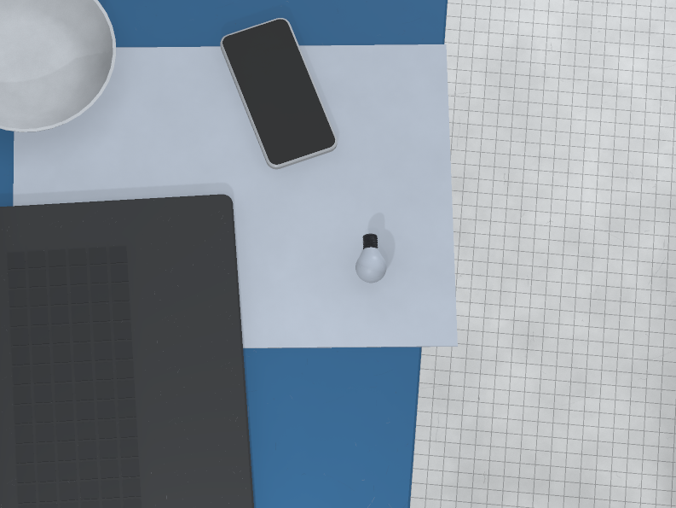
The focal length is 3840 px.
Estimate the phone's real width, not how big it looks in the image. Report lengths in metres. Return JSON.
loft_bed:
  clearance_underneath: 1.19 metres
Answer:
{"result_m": 0.07}
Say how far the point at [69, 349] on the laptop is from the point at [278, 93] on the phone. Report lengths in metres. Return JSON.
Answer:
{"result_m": 0.32}
